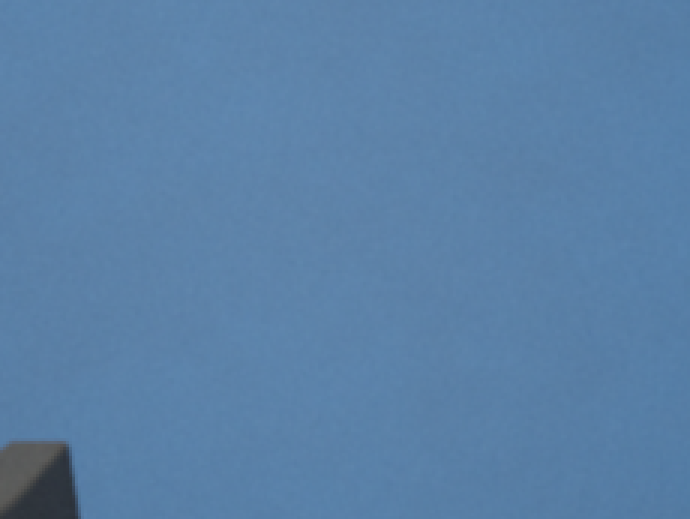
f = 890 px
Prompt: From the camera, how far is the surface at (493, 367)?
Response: 10.1 in

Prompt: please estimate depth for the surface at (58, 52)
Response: 12.3 in

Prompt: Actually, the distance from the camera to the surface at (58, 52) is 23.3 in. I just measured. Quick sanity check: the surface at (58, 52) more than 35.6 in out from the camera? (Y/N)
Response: N

